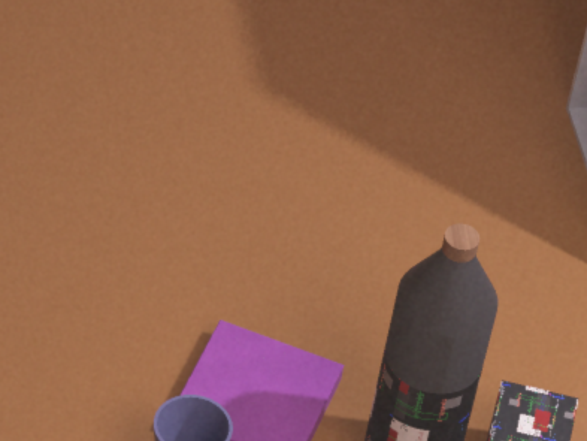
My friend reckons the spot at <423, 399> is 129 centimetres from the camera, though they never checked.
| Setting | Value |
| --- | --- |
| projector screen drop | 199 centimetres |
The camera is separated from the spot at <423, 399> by 293 centimetres.
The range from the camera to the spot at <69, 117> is 331 centimetres.
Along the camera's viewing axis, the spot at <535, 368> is 317 centimetres out.
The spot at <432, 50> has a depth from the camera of 344 centimetres.
